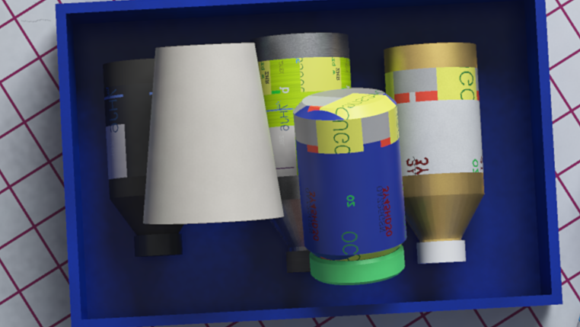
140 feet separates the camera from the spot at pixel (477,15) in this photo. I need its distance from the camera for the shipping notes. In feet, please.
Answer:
It looks closer to 6.4 feet, so I'd double-check that 140 feet.
